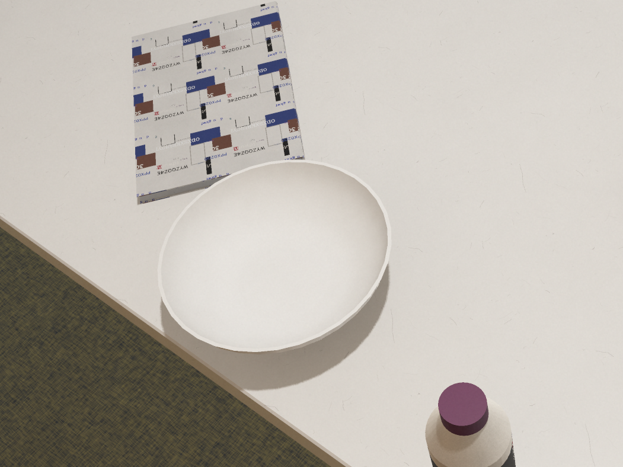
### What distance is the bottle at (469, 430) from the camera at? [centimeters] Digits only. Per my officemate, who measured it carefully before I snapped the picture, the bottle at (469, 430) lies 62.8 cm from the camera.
62.8

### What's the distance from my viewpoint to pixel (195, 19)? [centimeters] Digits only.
111.5

